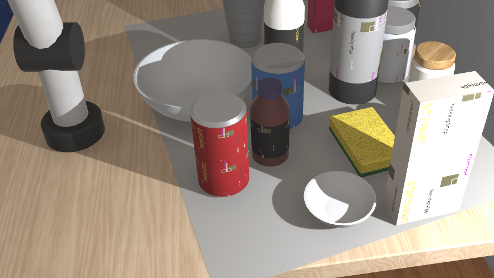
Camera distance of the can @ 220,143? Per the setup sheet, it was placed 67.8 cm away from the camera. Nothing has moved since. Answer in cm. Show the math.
Distance from the camera = 67.8 cm (given)
So the depth is 67.8 cm.
